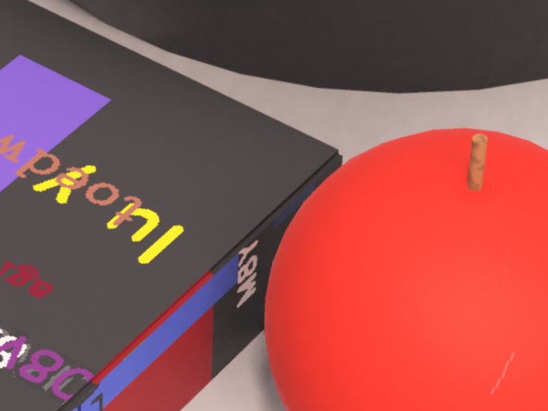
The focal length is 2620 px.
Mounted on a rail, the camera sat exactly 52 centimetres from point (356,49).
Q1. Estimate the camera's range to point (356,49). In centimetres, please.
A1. 52 centimetres

